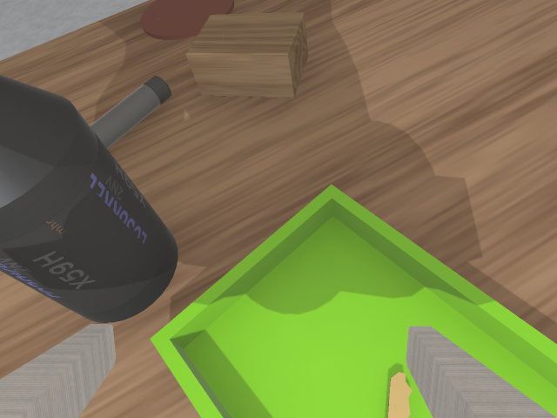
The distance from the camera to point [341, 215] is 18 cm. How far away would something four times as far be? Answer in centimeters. 72 cm
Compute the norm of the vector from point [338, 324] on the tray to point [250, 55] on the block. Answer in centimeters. approximately 16.9 cm
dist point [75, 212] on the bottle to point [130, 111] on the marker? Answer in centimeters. approximately 14.5 cm
